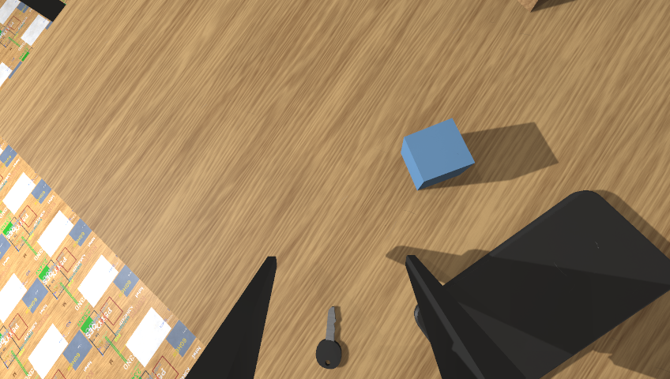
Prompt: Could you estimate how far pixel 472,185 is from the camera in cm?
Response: It's 19 cm away.

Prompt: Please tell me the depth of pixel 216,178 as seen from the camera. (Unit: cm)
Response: Approximately 23.5 cm.

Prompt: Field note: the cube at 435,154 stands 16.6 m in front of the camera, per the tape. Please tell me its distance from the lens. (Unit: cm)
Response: That 16.6 m doesn't fit this picture. I'd estimate 16.6 cm.

